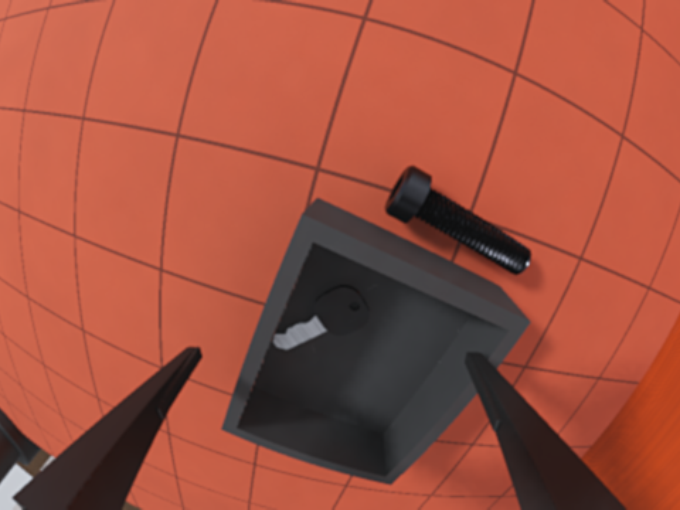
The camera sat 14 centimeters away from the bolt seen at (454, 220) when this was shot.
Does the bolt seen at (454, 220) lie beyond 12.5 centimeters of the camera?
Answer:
yes
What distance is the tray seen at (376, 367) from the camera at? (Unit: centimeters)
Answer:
18.6 centimeters
